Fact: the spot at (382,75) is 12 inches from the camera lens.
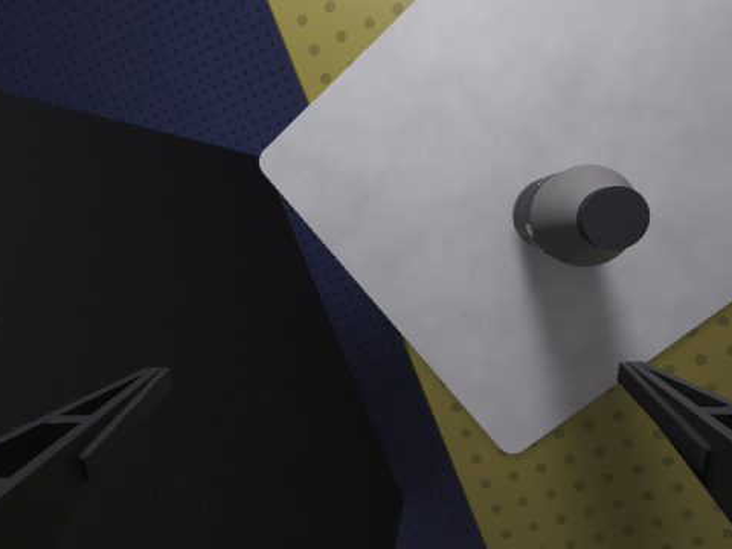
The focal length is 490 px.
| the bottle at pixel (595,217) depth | 6.6 inches. |
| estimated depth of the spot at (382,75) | 12 inches. |
